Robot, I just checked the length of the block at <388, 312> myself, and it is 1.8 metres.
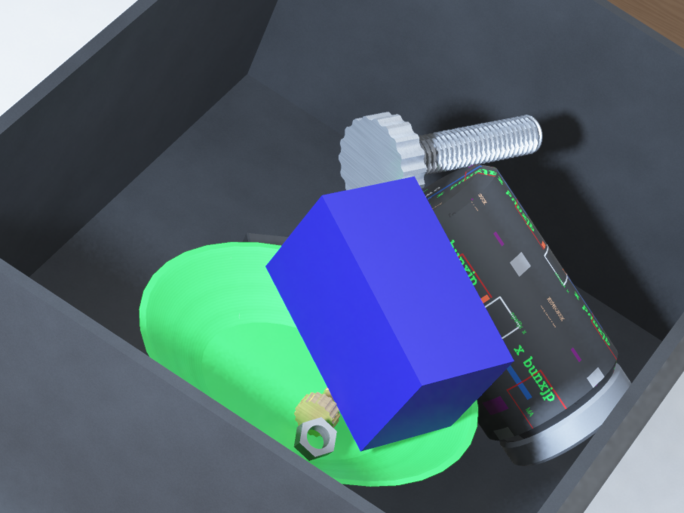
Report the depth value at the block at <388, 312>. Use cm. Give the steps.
1.8 metres can't be right, so I'll go by the picture.
Real size ~ 12.1 cm
Opposite edges: (327, 195), (447, 426)
Size in the image = sqrt((447 - 327)**2 + (426 - 195)**2) = 260 px
Focal length ~ 2920 px
Distance = focal length * real size / size in the image = 2920 * 12.1 / 260 = 135.9 cm
